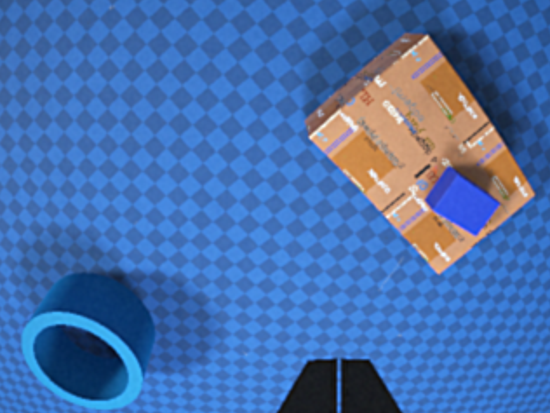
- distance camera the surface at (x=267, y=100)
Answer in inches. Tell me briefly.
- 9.6 inches from the camera.
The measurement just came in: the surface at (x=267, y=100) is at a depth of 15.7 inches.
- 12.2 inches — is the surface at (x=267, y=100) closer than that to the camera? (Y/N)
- N
